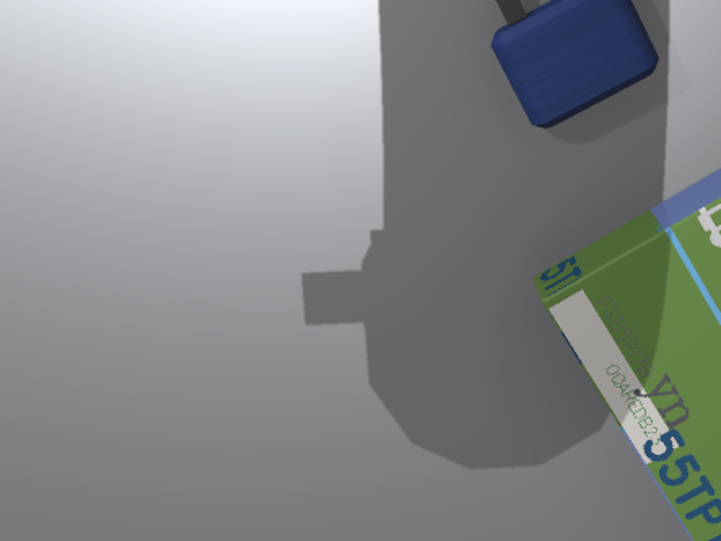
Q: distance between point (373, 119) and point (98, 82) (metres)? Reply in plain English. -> Looks like 0.087 m.
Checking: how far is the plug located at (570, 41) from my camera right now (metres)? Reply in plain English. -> It's 0.372 m away.
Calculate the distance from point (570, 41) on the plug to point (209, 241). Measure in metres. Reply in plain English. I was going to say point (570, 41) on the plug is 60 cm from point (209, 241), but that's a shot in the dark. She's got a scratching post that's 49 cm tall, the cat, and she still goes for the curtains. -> The distance is about 0.133 m.
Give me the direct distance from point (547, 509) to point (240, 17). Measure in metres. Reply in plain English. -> It's about 0.2 m.
